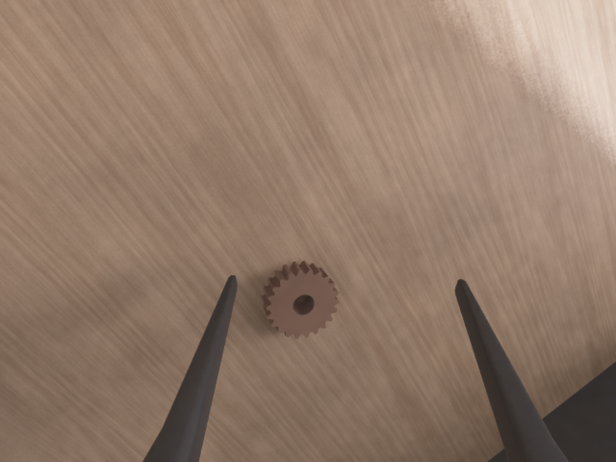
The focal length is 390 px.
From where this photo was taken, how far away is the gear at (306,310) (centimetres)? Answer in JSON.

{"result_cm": 19.1}

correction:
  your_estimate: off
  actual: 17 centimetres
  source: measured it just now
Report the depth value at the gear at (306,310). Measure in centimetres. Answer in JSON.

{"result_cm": 17}

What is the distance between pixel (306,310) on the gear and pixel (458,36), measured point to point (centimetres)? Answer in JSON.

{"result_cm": 13.3}

